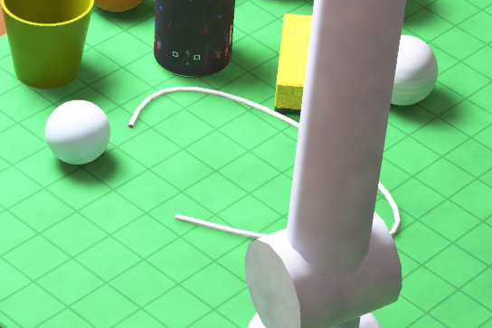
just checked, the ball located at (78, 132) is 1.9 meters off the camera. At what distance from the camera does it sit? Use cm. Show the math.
Distance from the camera ≈ 190.0 cm (your figure)
There's nothing to calculate: the depth is 190.0 cm.
